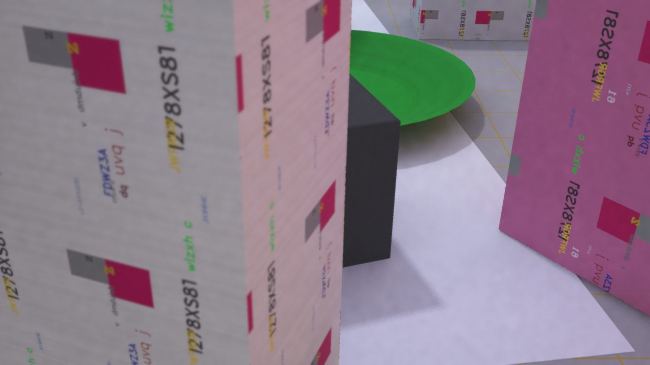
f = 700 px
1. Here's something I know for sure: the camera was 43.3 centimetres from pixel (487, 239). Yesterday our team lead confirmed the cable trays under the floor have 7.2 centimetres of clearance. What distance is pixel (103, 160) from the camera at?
It's 20.4 centimetres away.
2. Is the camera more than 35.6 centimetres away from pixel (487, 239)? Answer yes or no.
yes
